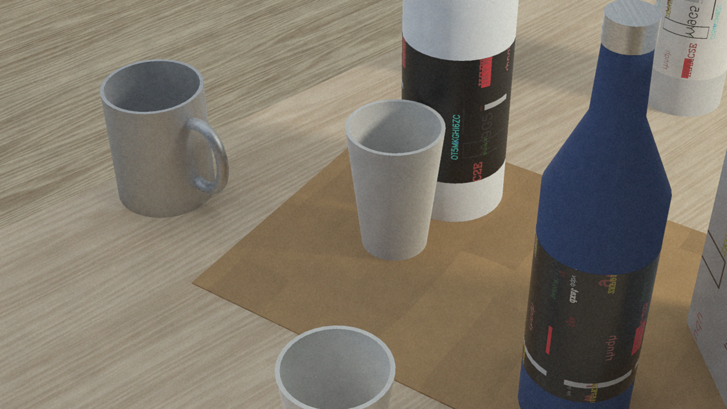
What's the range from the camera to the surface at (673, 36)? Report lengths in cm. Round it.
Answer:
101 cm
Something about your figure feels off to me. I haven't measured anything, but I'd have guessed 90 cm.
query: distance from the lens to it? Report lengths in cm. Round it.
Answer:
101 cm
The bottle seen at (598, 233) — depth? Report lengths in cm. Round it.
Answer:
63 cm
